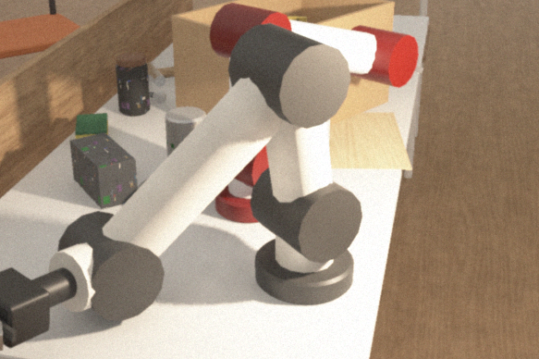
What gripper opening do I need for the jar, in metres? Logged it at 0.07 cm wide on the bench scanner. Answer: About 0.07 metres, going by the photo. Is 0.07 cm a typo?
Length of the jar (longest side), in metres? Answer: about 0.14 metres
